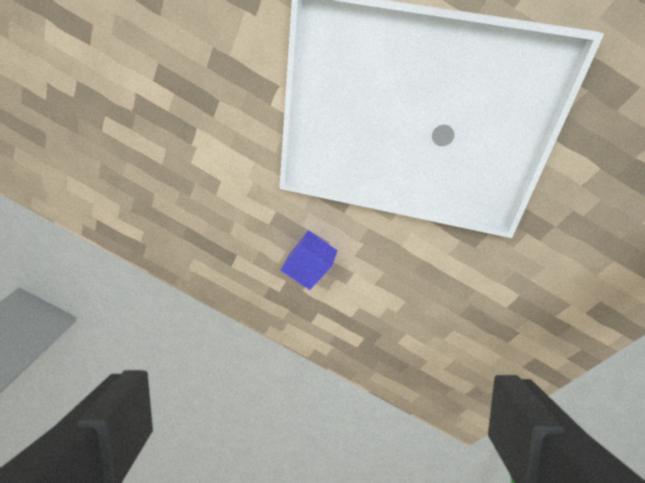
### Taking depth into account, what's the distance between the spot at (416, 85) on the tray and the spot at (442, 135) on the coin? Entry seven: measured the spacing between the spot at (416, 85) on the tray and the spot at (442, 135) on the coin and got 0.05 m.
0.05 m

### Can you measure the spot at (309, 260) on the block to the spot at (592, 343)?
0.326 m

